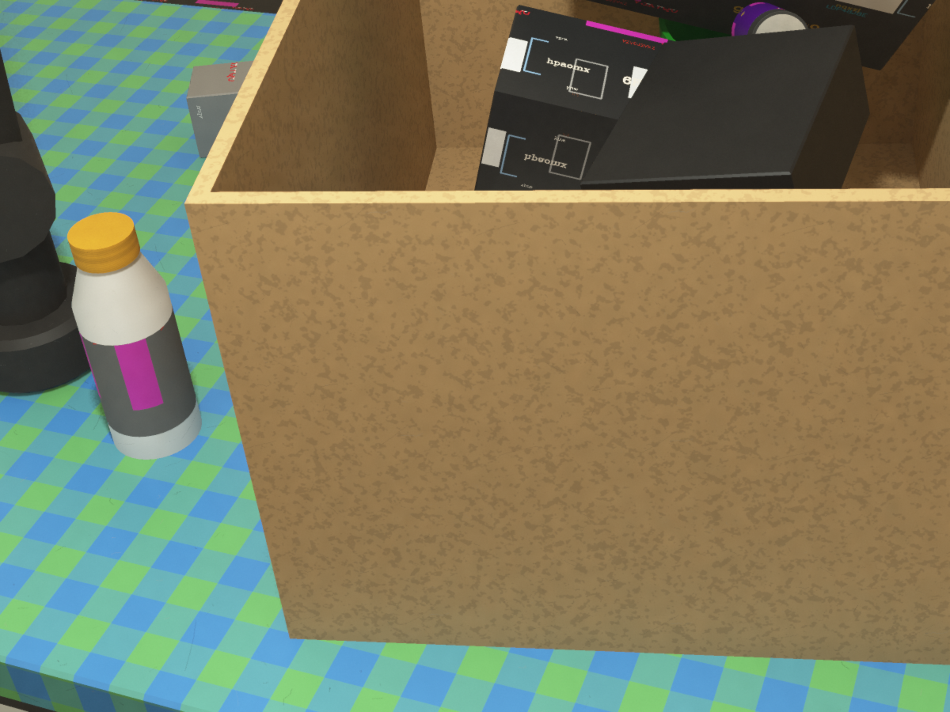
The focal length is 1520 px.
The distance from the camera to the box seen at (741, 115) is 57 cm.
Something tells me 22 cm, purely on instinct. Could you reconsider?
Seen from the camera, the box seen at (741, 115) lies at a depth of 57 cm.
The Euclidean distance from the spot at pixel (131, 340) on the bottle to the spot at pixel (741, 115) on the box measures 30 cm.
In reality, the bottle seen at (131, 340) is 4 cm wide.
